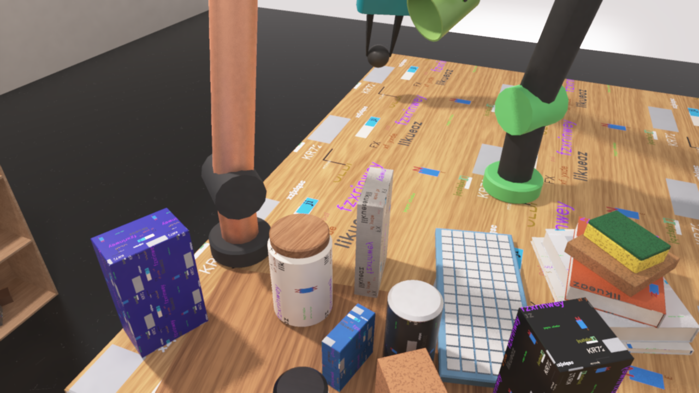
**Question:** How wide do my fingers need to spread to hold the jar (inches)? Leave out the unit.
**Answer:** 3.2

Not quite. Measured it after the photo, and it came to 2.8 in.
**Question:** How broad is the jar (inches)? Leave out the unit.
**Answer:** 2.8

